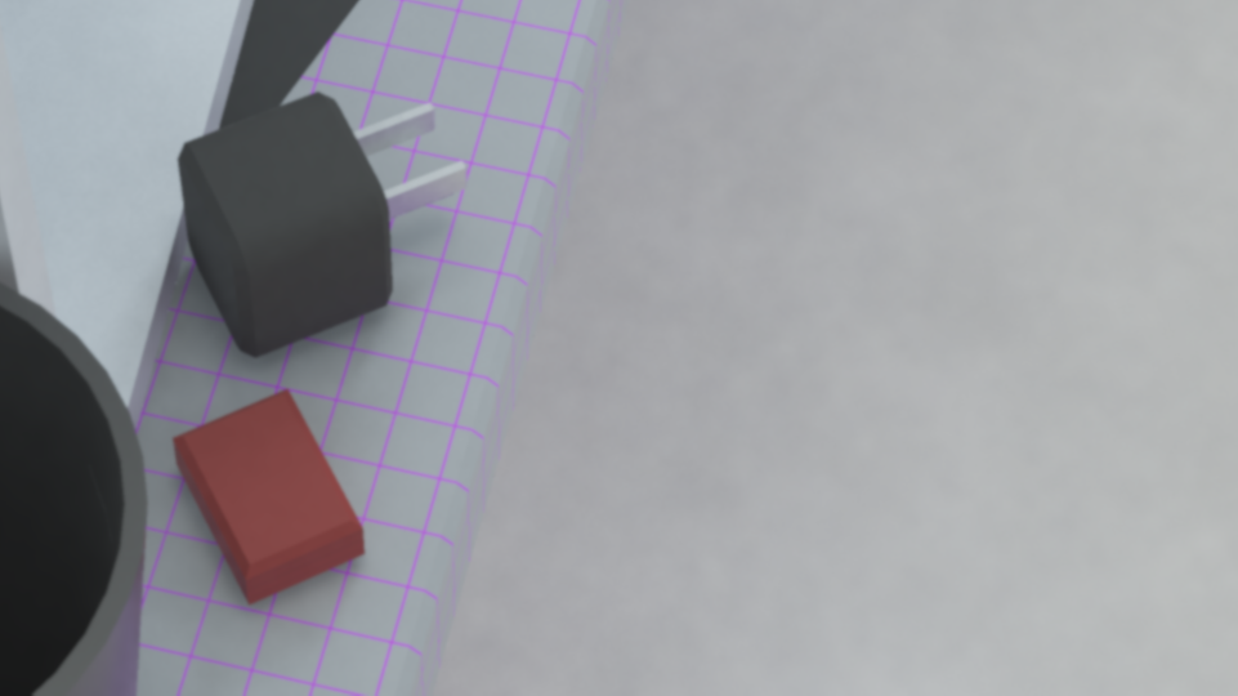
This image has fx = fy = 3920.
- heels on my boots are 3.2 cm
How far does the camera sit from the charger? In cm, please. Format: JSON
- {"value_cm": 62.7}
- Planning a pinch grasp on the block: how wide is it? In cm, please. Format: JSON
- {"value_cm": 2.1}
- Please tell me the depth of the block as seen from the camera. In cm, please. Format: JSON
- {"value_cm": 62.6}
